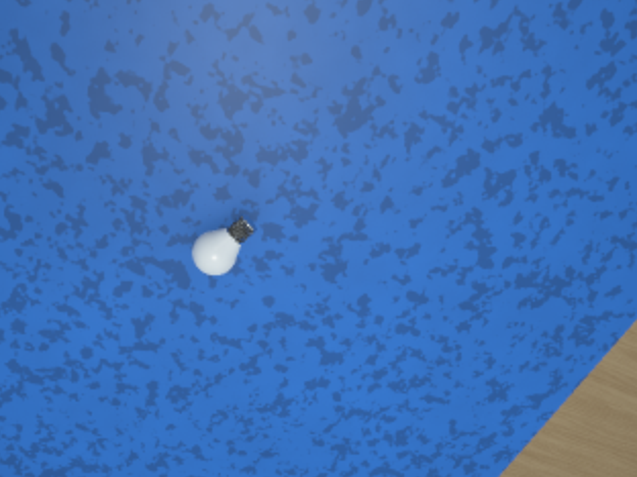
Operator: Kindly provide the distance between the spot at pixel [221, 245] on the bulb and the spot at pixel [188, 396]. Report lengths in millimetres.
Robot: 123mm
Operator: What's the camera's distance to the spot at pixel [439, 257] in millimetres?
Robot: 347mm
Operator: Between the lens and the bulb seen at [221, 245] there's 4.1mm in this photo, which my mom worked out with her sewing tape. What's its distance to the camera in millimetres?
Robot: I think there's been a mix-up: it looks like 304mm, not 4.1mm.
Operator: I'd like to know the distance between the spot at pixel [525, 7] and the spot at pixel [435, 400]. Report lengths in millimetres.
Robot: 239mm
